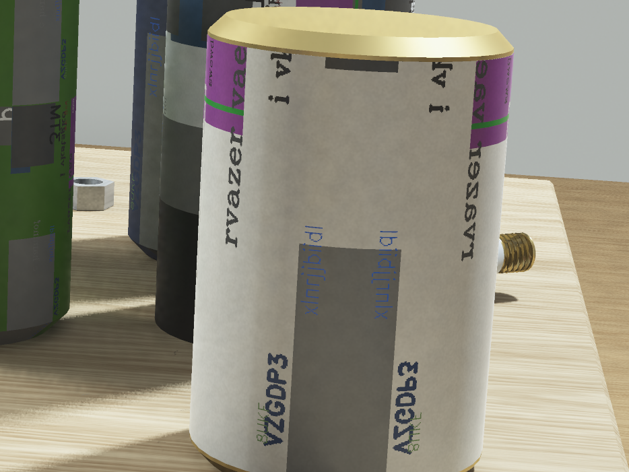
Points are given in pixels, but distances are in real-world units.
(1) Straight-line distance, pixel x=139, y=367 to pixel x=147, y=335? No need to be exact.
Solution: Approximately 3cm.
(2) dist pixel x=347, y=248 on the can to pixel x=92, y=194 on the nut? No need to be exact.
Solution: Approximately 34cm.
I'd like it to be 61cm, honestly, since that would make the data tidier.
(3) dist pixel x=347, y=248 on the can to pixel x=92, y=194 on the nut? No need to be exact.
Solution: Approximately 34cm.
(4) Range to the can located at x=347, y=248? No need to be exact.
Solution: Approximately 42cm.
